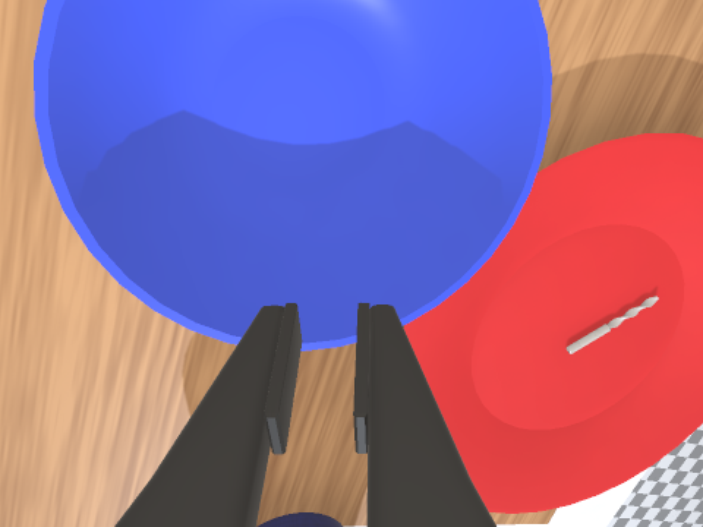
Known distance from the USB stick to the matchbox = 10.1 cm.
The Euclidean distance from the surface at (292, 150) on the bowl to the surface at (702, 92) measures 17.7 cm.
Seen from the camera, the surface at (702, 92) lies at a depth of 23.1 cm.
